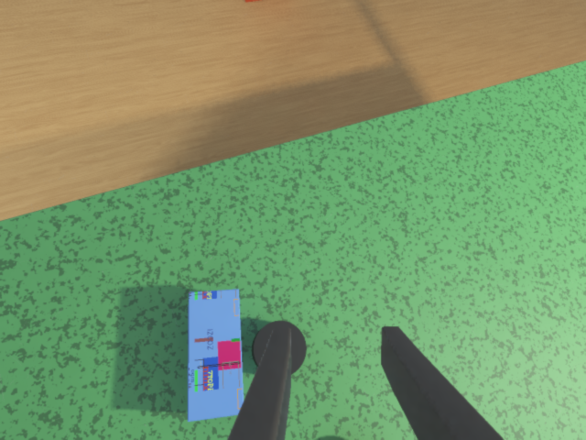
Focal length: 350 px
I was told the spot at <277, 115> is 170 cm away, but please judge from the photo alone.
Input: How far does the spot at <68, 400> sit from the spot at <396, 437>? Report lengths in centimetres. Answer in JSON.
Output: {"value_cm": 31}
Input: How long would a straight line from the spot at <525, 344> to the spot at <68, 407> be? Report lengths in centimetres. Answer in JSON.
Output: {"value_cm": 48.2}
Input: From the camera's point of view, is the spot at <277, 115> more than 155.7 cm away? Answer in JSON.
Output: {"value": false}
